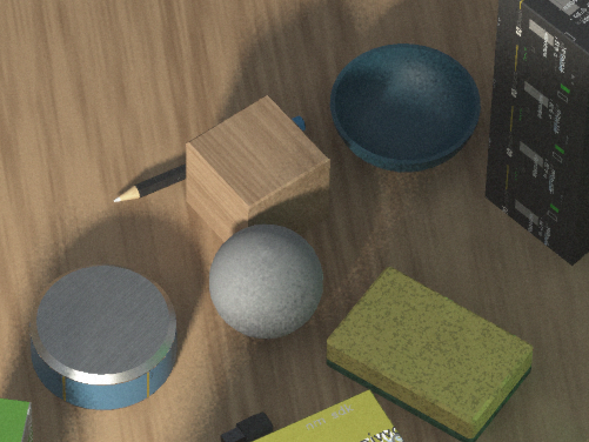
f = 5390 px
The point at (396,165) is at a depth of 3.19 m.
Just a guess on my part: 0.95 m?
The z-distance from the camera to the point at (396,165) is 3.19 m.
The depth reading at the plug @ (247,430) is 3.1 m.
